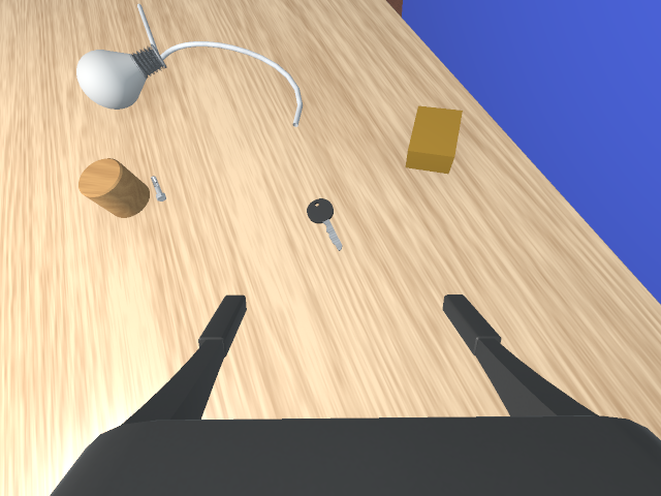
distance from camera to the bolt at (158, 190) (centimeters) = 30.7
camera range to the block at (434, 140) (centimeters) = 26.9
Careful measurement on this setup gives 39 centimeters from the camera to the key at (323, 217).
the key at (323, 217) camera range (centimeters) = 39
